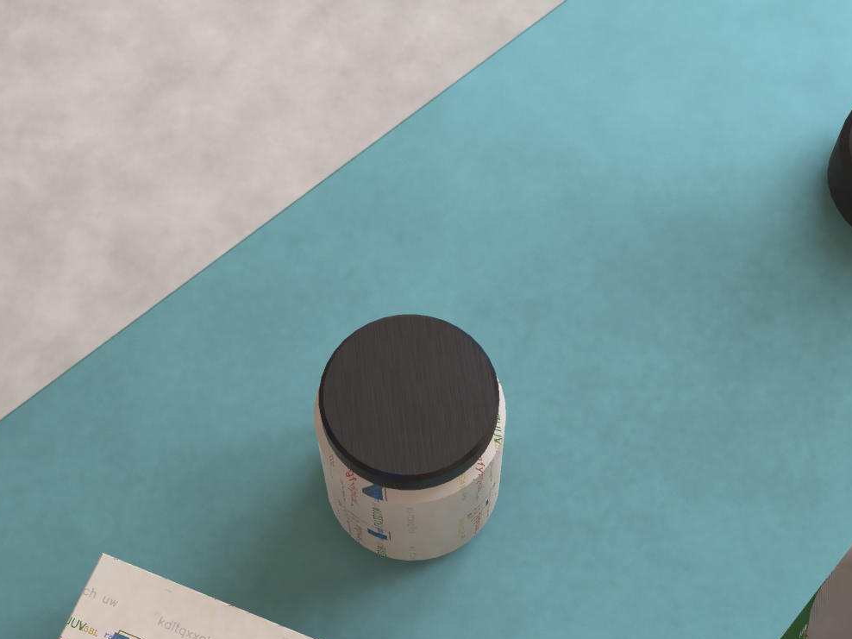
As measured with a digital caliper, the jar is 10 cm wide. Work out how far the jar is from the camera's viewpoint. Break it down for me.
Physical size = 10.0 cm, as given
Opposite edges: (320, 455), (505, 418)
Size in the image = √((505 - 320)² + (455 - 418)²) = 189 px
Focal length ≈ 1610 px
Distance from the camera = focal length · physical size / size in the image = 1610 · 10.0 / 189 = 85.2 cm
